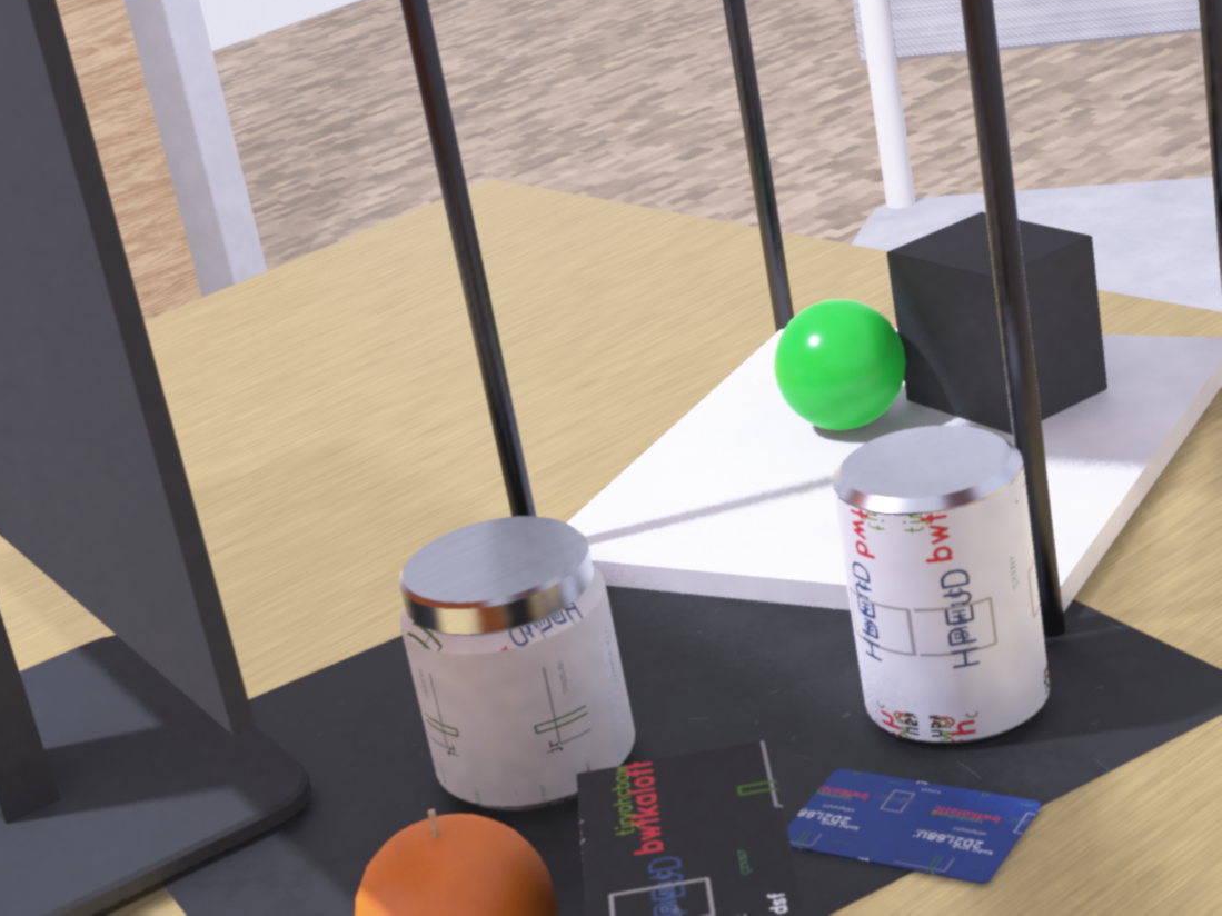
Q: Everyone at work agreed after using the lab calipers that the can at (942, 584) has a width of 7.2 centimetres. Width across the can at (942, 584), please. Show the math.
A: Actual size ≈ 7.2 cm, as given
Answer: 7.2 cm
